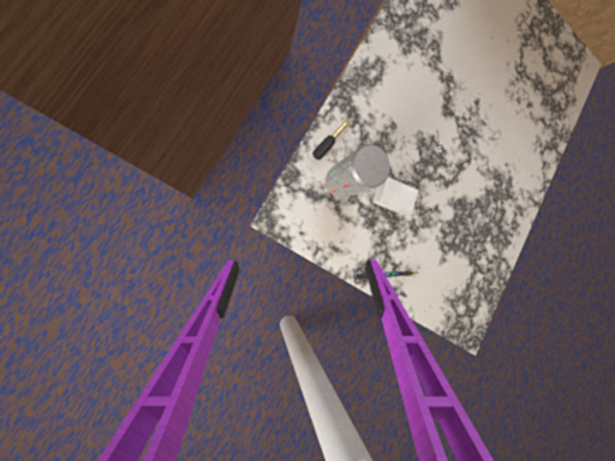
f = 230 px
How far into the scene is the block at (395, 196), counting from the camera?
About 45.9 centimeters.

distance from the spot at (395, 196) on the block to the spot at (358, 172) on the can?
About 15.6 centimeters.

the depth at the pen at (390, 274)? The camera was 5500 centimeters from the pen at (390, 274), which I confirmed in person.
About 48.2 centimeters, going by the photo. Is 5500 centimeters a typo?

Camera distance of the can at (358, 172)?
About 34 centimeters.

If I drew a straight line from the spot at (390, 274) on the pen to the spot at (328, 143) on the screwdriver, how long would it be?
About 29.1 centimeters.

